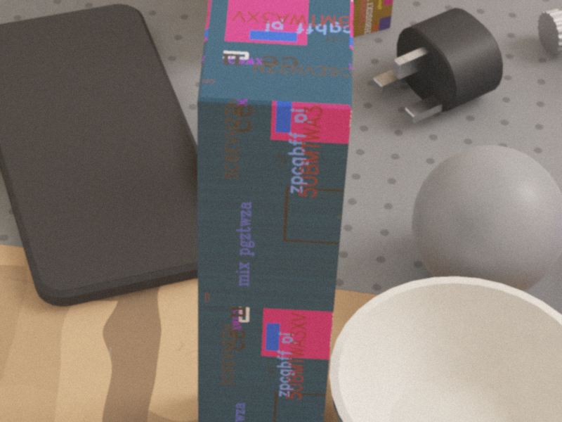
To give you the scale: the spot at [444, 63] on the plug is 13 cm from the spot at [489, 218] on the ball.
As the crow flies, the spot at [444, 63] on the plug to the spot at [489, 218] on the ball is 13 cm.
